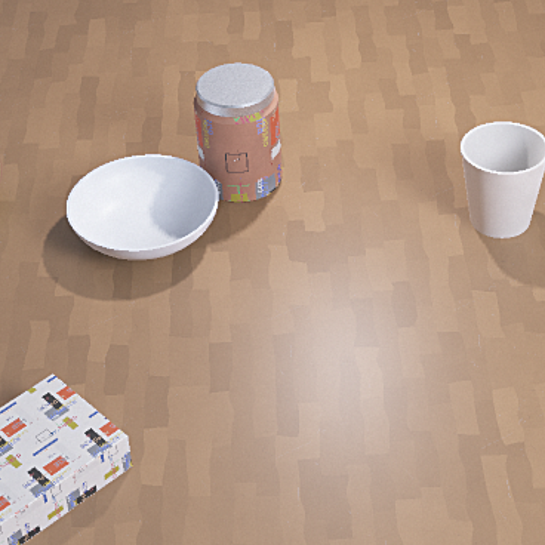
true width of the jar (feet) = 0.3
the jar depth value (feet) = 4.9
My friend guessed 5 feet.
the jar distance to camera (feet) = 4.9
